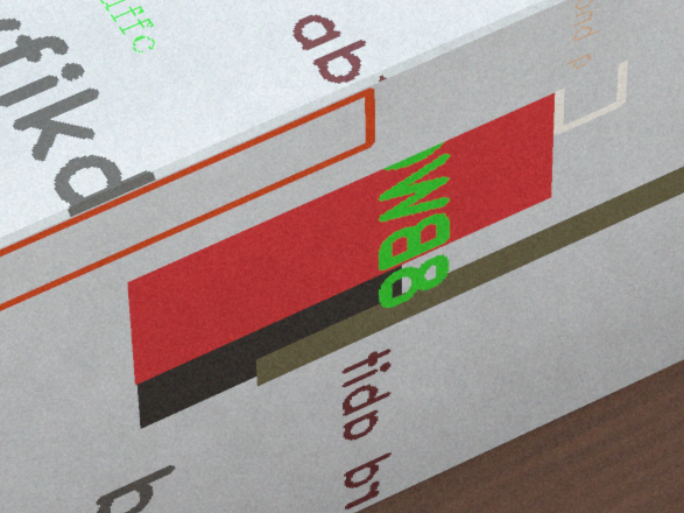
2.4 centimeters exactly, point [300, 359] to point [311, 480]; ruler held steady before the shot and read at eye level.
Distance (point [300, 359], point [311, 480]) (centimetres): 2.4
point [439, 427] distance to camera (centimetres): 59
